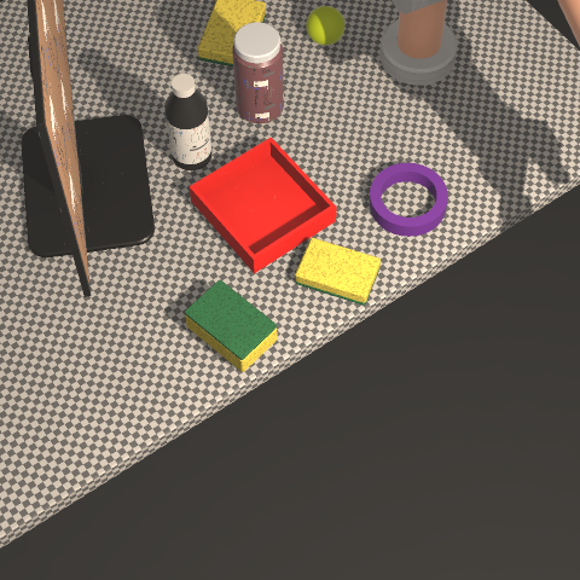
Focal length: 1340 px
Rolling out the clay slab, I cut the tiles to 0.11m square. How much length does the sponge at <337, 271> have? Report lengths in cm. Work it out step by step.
Depth: about 174.8 cm
Endpoints: (302, 259), (373, 282)
Size in pixels = sqrt((373 - 302)^2 + (282 - 259)^2) = 75 px
Real size = depth * size in pixels / focal length = 174.8 * 75 / 1340 = 9.8 cm
